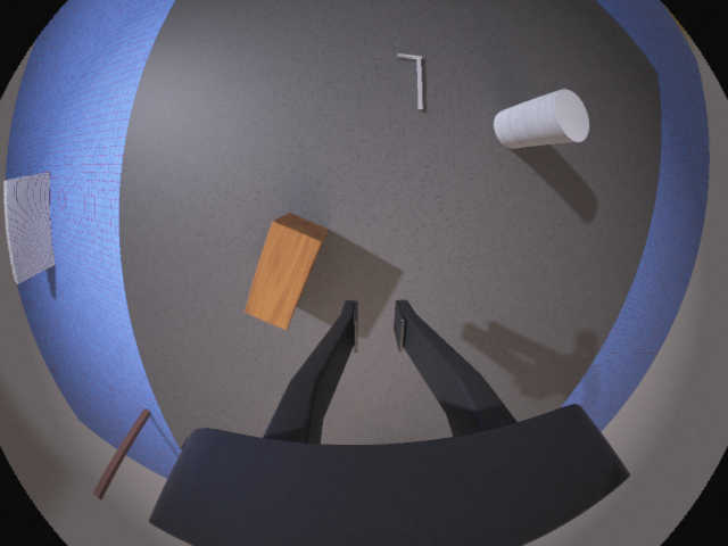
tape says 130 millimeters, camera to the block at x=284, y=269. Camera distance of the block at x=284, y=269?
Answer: 130 millimeters
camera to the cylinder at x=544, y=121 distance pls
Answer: approx. 91 millimeters
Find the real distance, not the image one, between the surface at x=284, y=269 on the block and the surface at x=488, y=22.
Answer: approx. 238 millimeters
